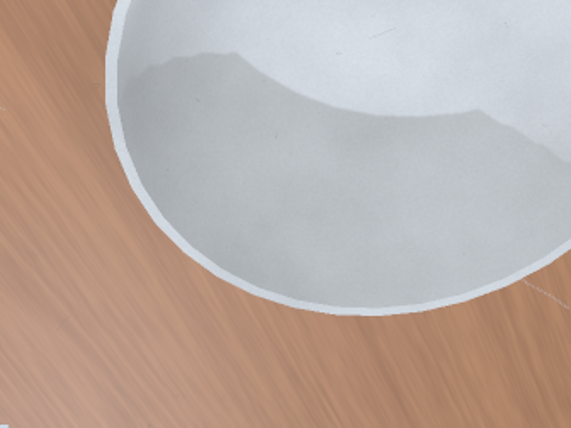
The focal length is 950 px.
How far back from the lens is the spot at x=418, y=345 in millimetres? Around 343 mm
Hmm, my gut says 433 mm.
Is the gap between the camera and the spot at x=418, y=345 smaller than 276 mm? Nope
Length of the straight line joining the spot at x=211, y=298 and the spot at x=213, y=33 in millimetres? Around 101 mm
